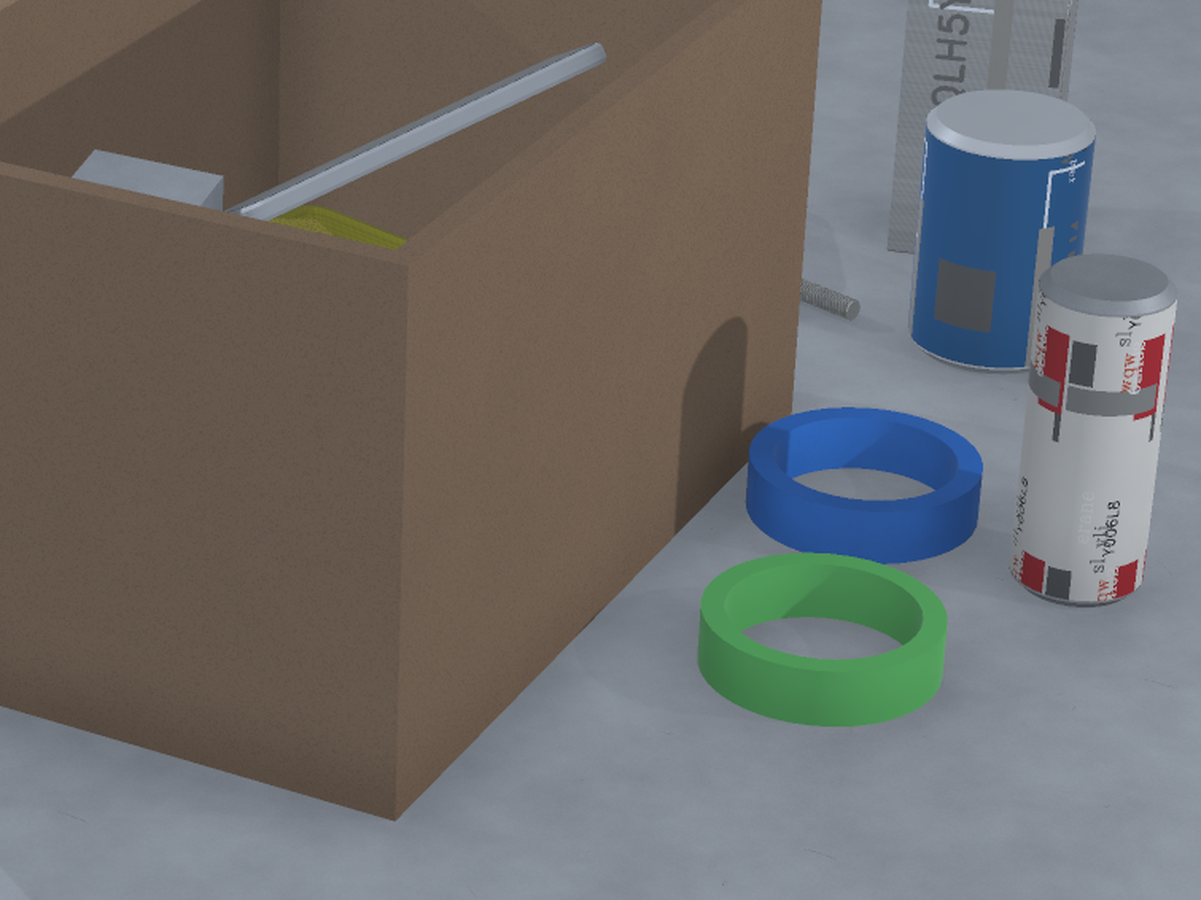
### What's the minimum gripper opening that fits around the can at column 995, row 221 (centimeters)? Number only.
7

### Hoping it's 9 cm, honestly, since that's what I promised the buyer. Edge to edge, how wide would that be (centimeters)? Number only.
7

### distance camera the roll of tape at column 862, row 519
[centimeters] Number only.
160

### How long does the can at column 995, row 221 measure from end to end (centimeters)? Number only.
13

